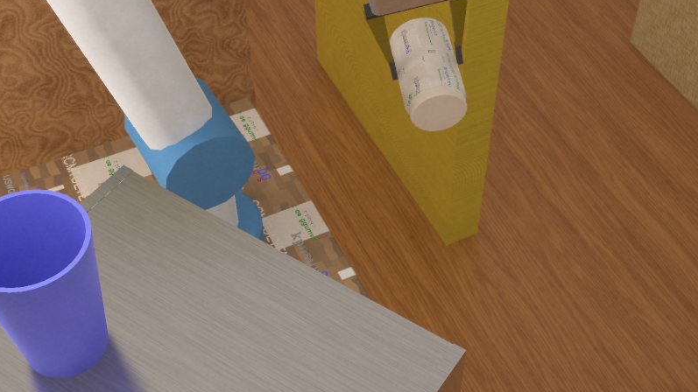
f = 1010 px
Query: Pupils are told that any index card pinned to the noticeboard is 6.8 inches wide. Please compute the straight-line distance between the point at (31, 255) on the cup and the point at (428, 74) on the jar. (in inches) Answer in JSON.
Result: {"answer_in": 27}
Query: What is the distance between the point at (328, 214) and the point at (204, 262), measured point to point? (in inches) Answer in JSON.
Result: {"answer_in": 68.3}
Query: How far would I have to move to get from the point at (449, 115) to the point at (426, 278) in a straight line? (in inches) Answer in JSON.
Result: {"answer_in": 43.3}
